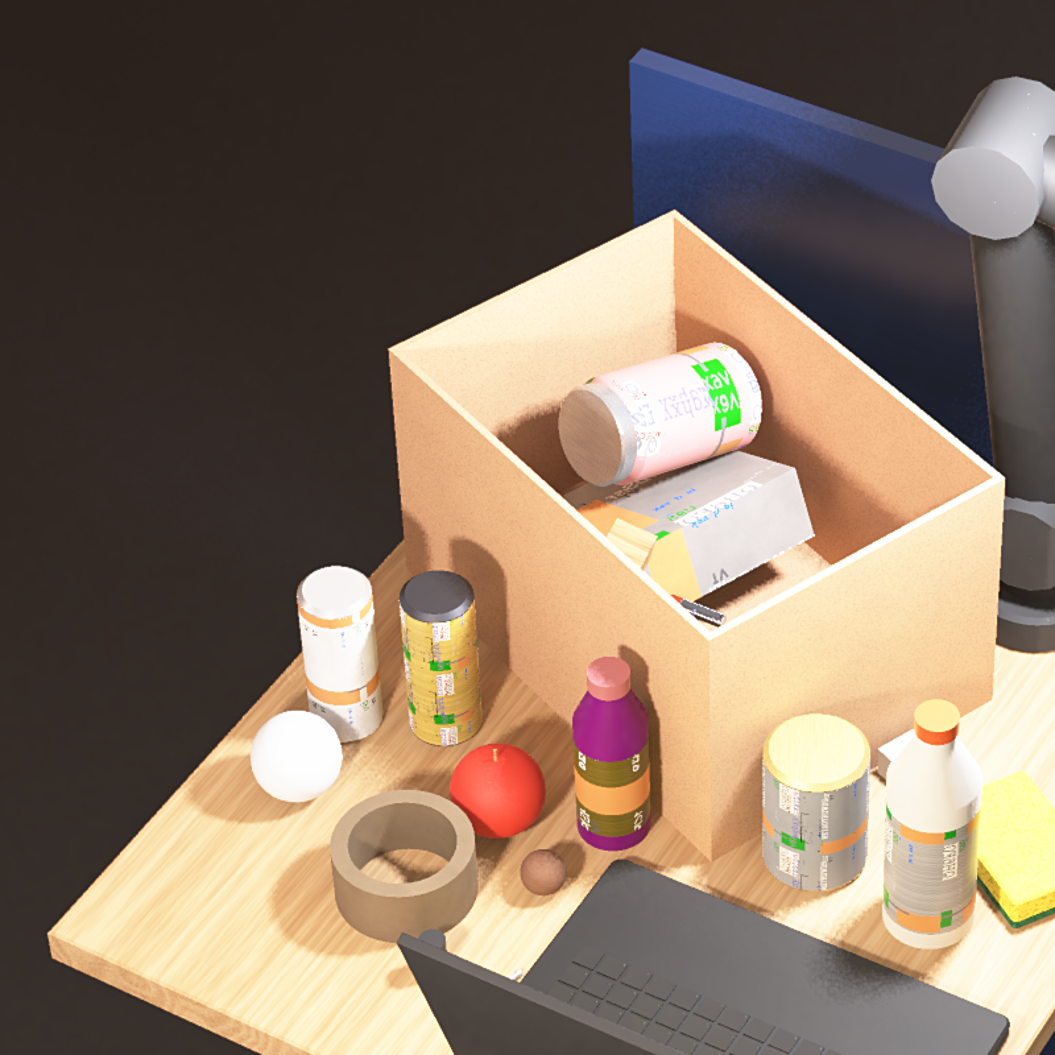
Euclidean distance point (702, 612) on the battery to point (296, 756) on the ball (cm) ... 31
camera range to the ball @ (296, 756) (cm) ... 283
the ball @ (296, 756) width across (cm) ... 6
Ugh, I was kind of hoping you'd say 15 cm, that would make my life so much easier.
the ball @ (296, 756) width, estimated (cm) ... 6
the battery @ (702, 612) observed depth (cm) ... 290
